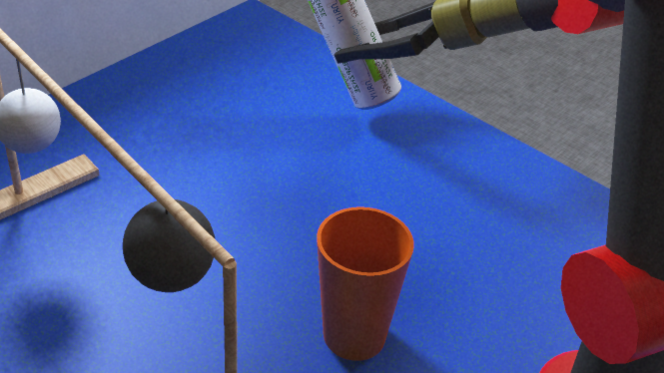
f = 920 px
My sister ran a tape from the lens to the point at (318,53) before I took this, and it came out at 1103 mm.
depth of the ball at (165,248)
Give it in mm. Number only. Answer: 588
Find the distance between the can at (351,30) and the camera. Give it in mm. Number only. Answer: 928
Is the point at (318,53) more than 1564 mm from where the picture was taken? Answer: No
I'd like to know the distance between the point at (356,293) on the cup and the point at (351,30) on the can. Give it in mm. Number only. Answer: 330
